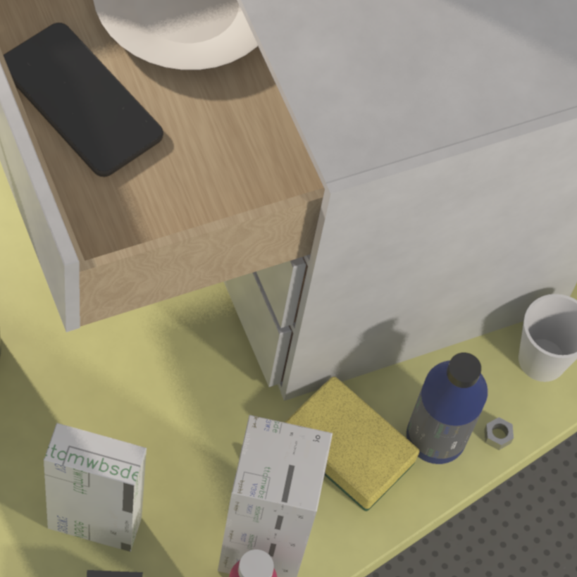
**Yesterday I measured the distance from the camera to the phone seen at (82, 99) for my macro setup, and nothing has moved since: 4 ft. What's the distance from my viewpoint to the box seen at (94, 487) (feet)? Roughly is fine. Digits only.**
4

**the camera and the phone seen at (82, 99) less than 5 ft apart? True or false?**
True.

